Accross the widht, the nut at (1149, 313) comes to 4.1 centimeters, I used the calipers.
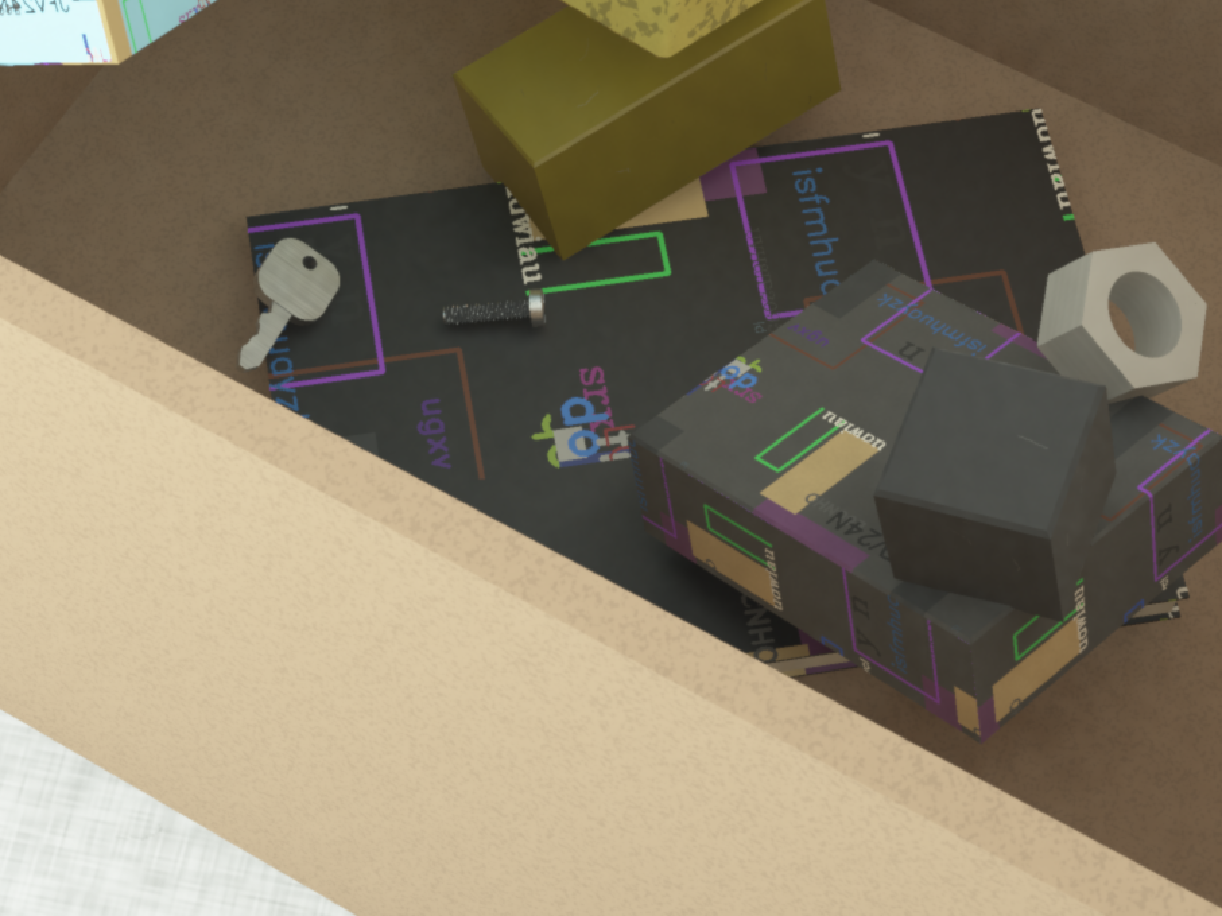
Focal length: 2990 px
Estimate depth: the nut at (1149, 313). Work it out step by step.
Real span ≈ 4.1 cm (your figure)
Edges: (1039, 336), (1204, 312)
Span in the image = sqrt((1204 - 1039)^2 + (336 - 312)^2) = 167 px
Distance = focal length * real span / span in the image = 2990 * 4.1 / 167 = 73.4 cm
